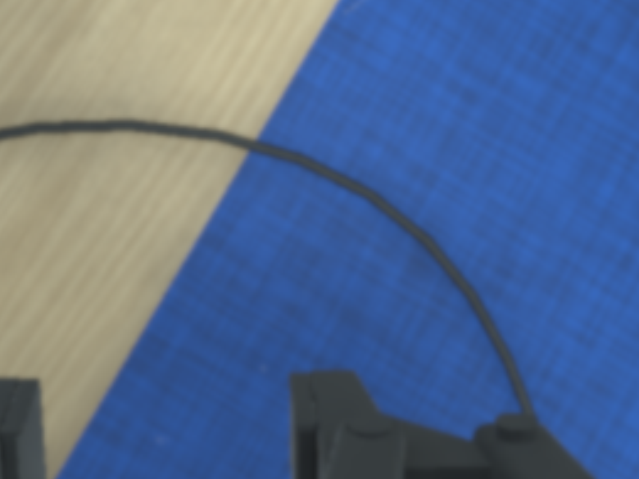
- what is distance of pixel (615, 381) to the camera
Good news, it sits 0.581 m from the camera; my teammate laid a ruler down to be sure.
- The range from the camera to pixel (615, 381) is 0.581 m.
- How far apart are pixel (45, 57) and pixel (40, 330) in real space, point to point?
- Measured point to point, pixel (45, 57) and pixel (40, 330) are 0.109 m apart.
